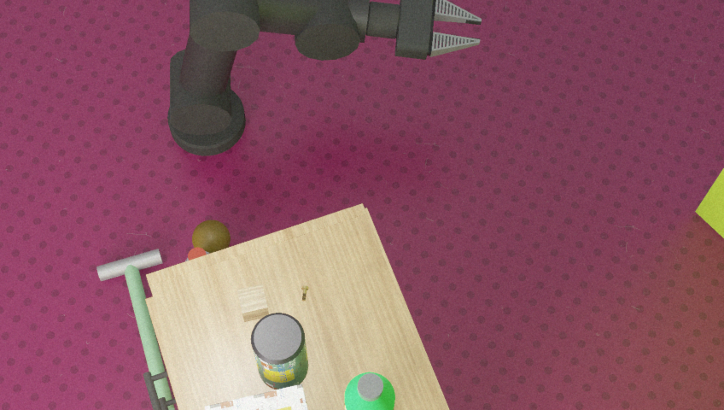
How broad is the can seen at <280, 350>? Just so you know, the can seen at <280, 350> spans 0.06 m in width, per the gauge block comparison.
0.06 m

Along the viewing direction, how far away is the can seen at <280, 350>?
1.28 m

